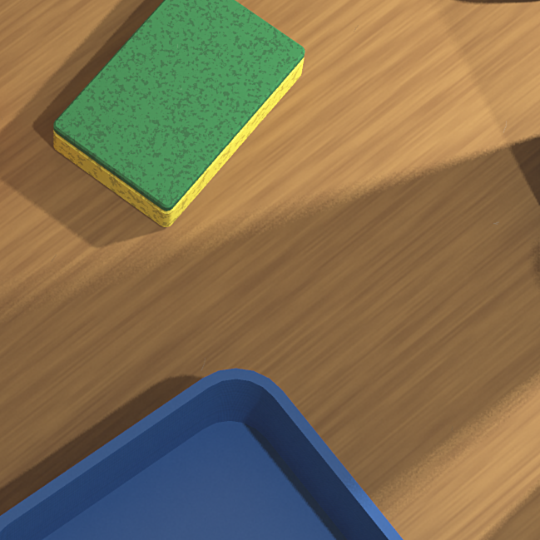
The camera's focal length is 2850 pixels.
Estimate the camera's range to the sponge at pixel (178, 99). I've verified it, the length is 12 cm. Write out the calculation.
Real size: about 12.0 cm (from the question)
Opposite edges: (103, 184), (252, 12)
Size in pixels = sqrt((252 - 103)^2 + (184 - 12)^2) = 228 px
Distance = focal length * real size / size in pixels = 2850 * 12.0 / 228 = 150.0 cm
